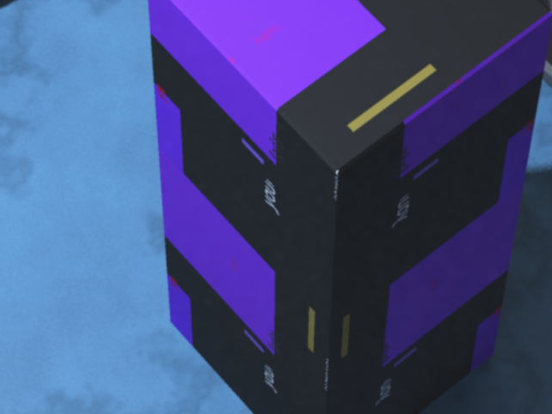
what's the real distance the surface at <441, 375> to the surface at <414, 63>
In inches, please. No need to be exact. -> 7 inches
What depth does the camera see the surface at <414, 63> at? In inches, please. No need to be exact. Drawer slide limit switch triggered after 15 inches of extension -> 27 inches
